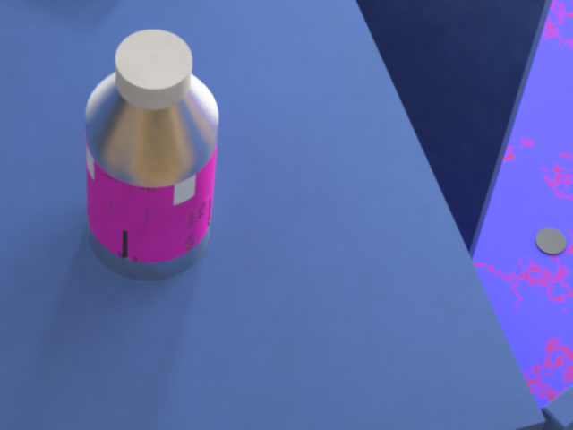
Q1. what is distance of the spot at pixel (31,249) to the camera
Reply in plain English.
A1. It's roughly 79.5 cm from the lens.

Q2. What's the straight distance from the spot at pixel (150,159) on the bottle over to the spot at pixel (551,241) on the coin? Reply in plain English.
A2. Roughly 68 cm in a straight line.

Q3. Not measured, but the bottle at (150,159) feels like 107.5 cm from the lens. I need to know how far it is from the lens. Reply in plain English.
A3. About 71.9 cm.

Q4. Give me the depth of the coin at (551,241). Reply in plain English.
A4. It's about 135 cm away.

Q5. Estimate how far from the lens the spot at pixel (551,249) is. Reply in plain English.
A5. Somewhere near 134.6 cm.

